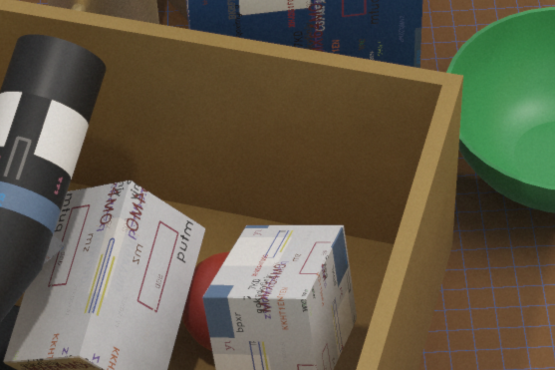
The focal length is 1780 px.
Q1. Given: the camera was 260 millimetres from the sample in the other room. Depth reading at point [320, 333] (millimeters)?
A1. 1058

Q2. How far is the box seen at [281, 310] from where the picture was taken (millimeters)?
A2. 1039

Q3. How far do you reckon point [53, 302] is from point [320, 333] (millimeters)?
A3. 181

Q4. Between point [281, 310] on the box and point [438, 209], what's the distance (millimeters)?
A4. 150

